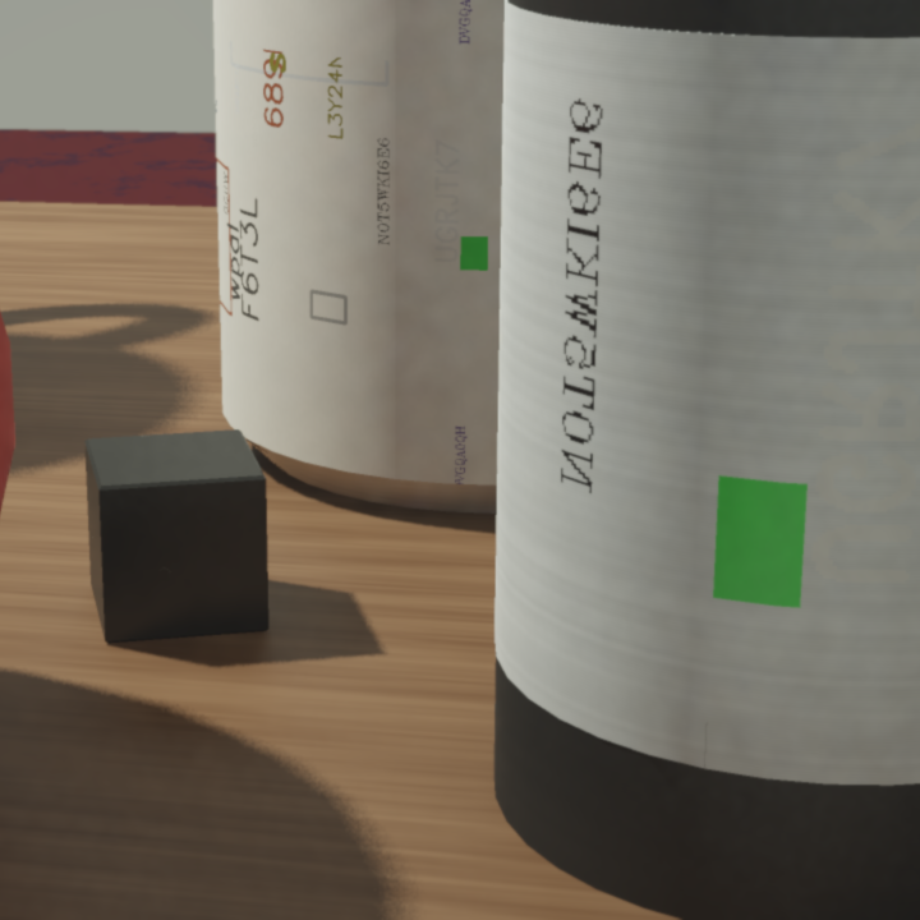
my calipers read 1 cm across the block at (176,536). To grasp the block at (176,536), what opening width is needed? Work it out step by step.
Physical size = 1.0 cm (from the question)
So the width is 1.0 cm.
